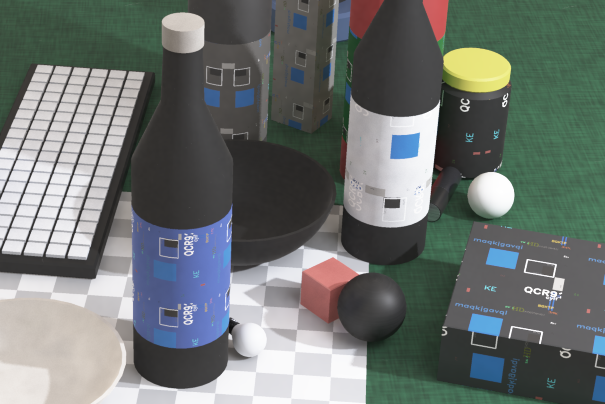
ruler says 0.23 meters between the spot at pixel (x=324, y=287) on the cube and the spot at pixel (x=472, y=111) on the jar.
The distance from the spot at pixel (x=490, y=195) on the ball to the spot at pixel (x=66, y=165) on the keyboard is 0.33 meters.
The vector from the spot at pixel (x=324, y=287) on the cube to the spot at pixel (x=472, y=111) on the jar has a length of 0.23 meters.
